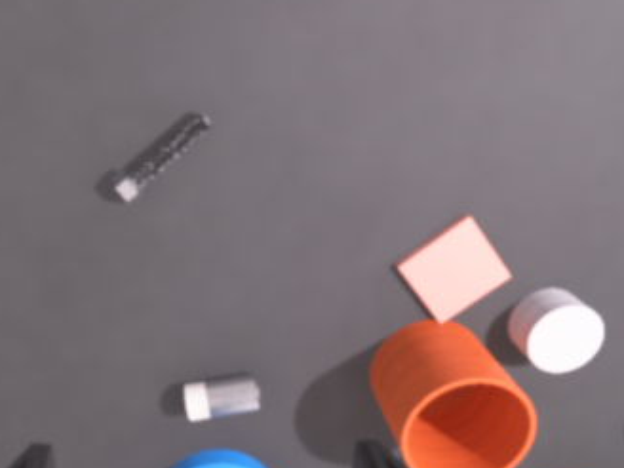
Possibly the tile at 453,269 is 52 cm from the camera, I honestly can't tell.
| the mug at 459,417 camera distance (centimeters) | 49 |
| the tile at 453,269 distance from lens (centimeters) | 46 |
